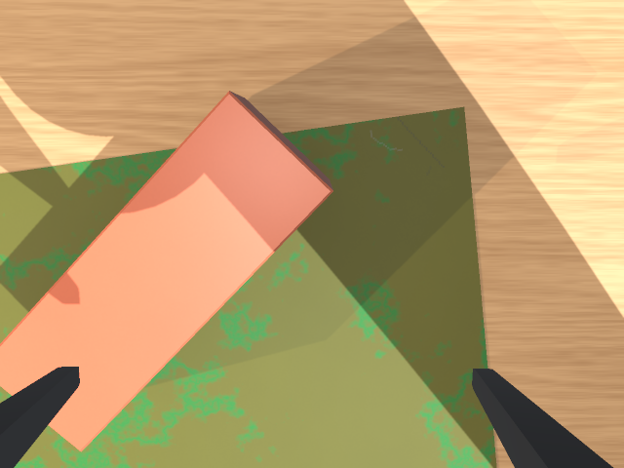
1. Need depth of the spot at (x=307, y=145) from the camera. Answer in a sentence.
I'd say 20.2 centimetres.
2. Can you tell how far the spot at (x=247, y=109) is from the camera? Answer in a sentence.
That's 16 centimetres.
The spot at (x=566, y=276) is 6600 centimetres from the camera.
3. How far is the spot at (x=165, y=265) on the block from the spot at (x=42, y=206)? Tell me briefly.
Somewhere around 6.9 centimetres.
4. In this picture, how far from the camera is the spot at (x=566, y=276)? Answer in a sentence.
6600 centimetres can't be right. It looks like about 21.2 centimetres.
